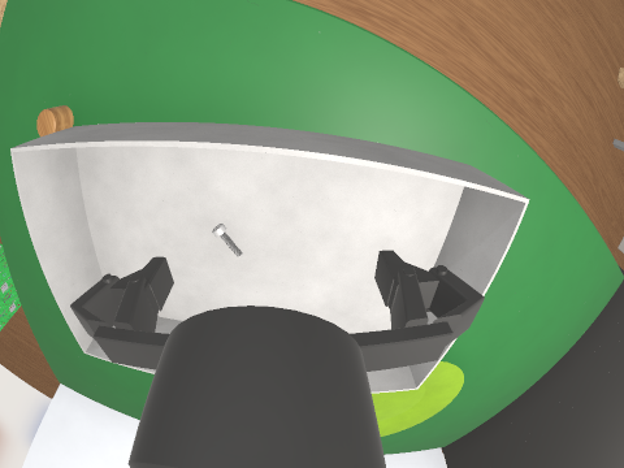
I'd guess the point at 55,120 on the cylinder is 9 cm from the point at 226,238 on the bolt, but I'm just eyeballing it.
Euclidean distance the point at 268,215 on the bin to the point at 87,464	58.9 cm.
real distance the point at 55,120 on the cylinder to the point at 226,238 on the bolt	15.4 cm.
